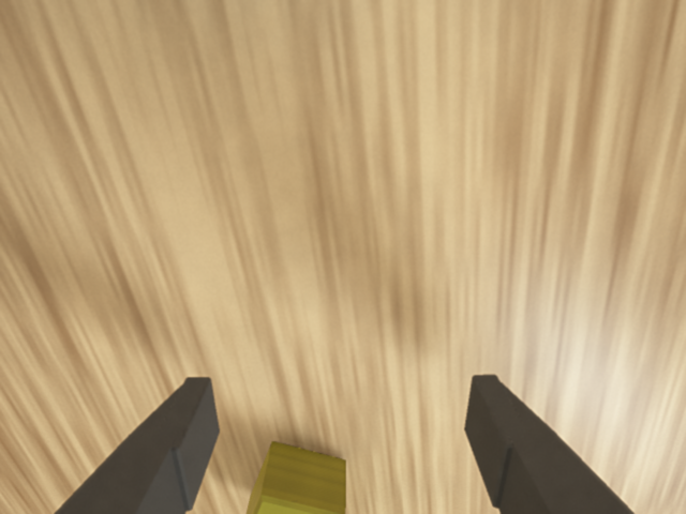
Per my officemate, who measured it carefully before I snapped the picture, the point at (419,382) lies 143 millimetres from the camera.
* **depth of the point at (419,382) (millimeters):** 143
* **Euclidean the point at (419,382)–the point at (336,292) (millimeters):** 48
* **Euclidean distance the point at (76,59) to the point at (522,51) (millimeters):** 112
